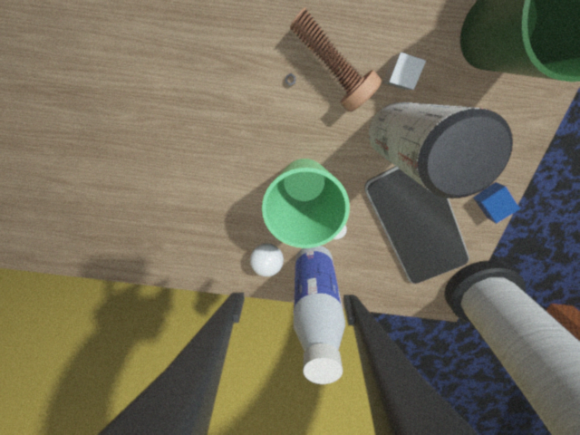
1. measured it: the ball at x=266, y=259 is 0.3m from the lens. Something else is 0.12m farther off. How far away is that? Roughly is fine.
0.42m
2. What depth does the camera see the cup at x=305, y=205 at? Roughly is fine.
around 0.29m
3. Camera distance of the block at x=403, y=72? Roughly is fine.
around 0.23m
